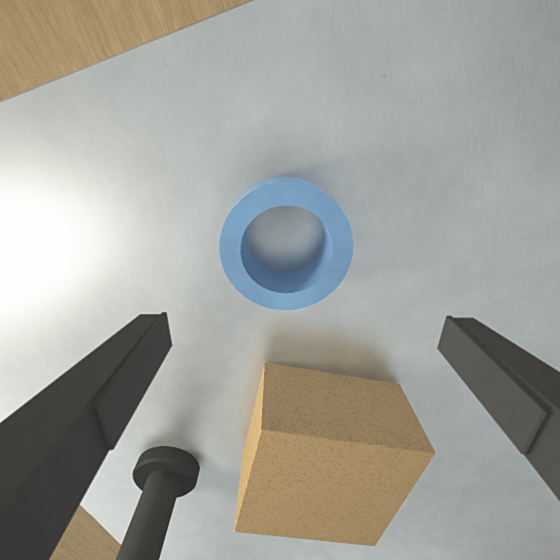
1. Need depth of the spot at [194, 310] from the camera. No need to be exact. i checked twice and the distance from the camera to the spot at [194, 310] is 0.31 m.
The depth is 0.31 m.
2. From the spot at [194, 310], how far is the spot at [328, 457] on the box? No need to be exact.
I get 0.2 m.
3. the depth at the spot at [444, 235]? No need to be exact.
It's 0.28 m away.
